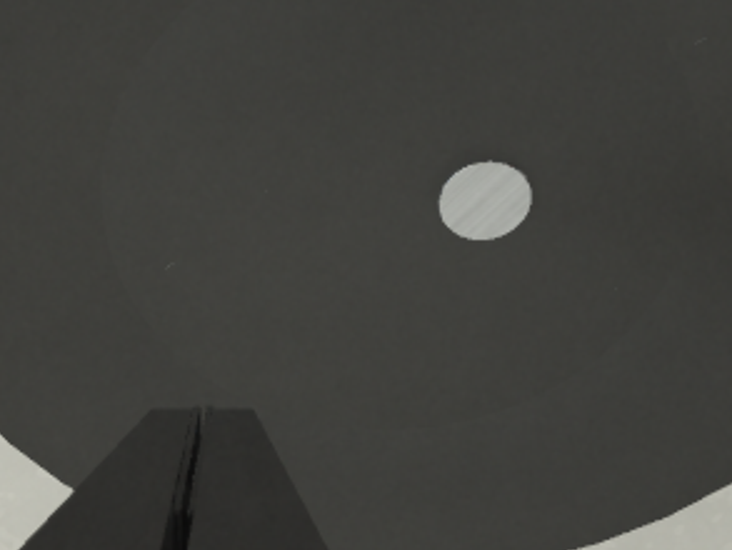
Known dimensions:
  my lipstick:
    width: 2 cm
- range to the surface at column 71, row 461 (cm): 22
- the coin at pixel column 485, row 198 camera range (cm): 18.6
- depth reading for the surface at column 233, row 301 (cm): 20.3
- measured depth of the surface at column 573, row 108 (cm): 17.6
